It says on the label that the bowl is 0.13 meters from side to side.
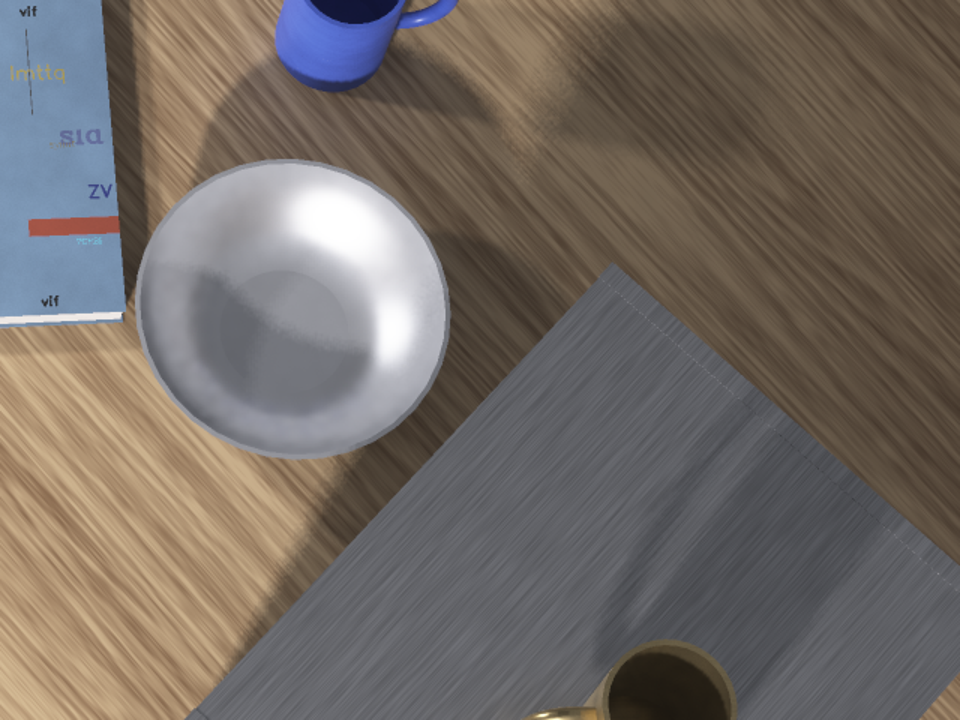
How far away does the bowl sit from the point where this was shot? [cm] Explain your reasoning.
Real size = 13.0 cm, as given
Edge pixels: (181, 198), (403, 419)
Size in pixels = √((403 - 181)² + (419 - 198)²) = 313 px
Focal length ≈ 4500 px
Distance from the camera = focal length · real size / size in pixels = 4500 · 13.0 / 313 = 186.9 cm
